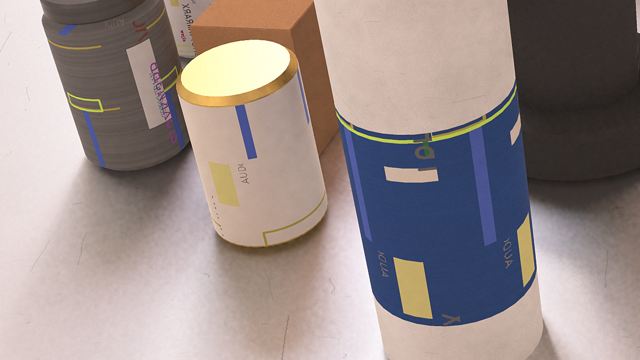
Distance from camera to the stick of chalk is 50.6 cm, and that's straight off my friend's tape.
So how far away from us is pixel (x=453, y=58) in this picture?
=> 58.4 cm.
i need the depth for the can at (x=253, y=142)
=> 77.1 cm.
